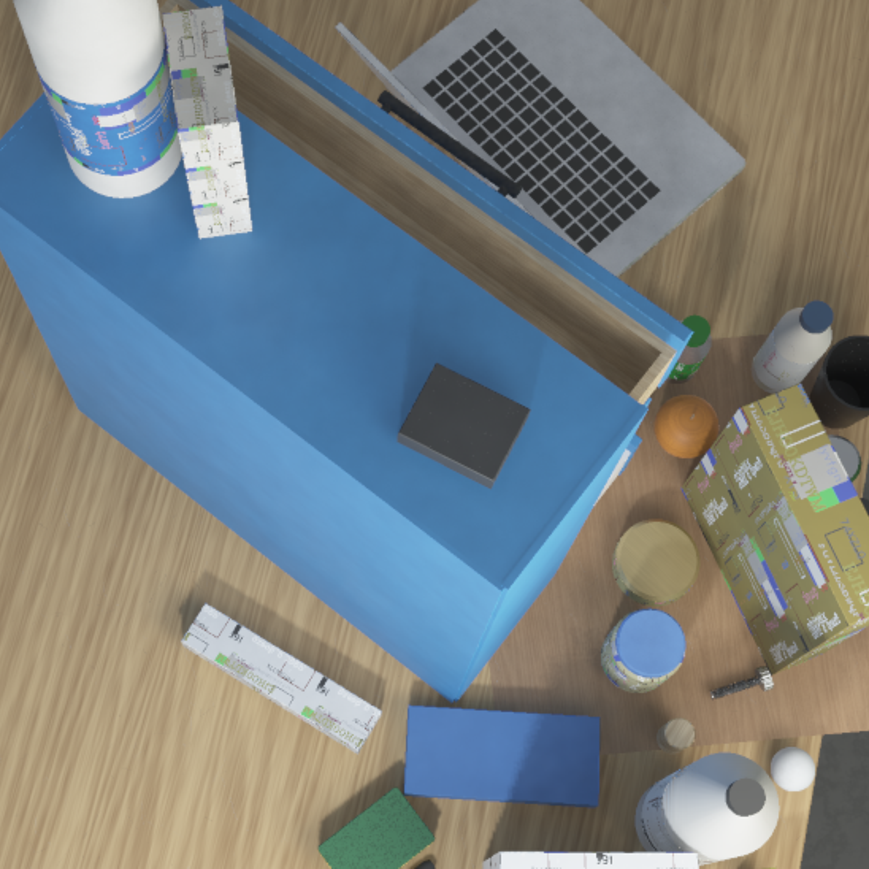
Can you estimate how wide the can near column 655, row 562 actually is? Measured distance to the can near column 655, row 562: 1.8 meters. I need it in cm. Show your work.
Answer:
Depth = 180.0 cm (from the question)
Opposite edges: (625, 533), (685, 592)
Apparent size = sqrt((685 - 625)**2 + (592 - 533)**2) = 84 px
Focal length ~ 1810 px
Real size = depth * apparent size / focal length = 180.0 * 84 / 1810 = 8.4 cm
